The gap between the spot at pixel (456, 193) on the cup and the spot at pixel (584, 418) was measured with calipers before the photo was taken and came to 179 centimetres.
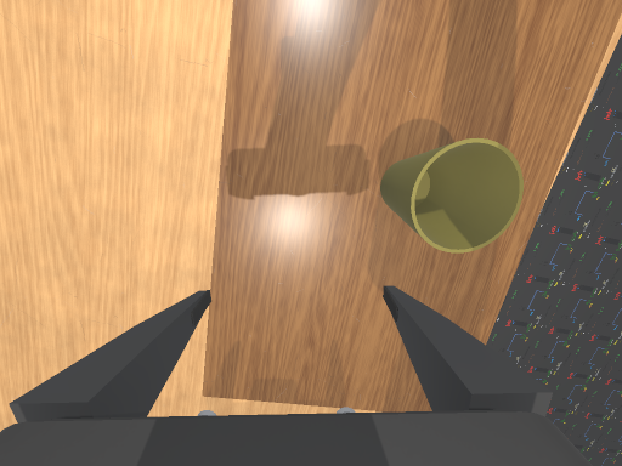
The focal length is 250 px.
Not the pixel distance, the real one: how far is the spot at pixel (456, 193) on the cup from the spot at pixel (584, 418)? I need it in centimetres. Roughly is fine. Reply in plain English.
179 centimetres

